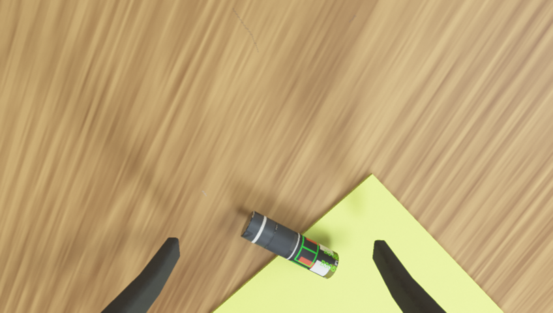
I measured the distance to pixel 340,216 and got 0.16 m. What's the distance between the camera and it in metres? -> Relative to the camera, pixel 340,216 sits at a depth of 0.16 m.
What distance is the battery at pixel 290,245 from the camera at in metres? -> The battery at pixel 290,245 is at a depth of 0.149 m.
